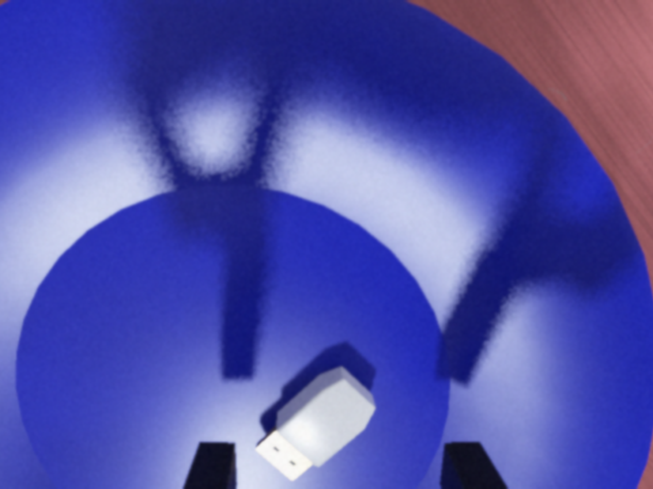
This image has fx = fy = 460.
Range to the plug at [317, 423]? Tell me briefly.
It's 4.7 inches away.
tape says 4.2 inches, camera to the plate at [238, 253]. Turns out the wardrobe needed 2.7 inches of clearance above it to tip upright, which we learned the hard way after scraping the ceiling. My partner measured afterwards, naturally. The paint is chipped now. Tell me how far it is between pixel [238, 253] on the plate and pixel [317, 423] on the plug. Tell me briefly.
Straight line: 1.8 inches.
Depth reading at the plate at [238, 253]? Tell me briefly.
It's 4.2 inches, as stated.
